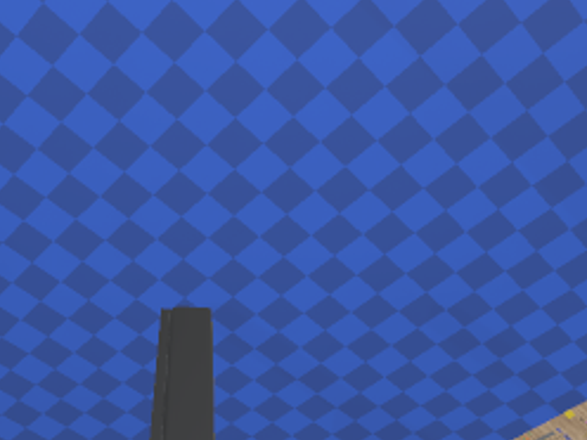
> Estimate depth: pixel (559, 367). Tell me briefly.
The range from the camera to pixel (559, 367) is 31.4 centimeters.
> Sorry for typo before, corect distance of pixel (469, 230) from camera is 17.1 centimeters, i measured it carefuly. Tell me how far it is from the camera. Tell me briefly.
The depth at pixel (469, 230) is 17.1 centimeters.
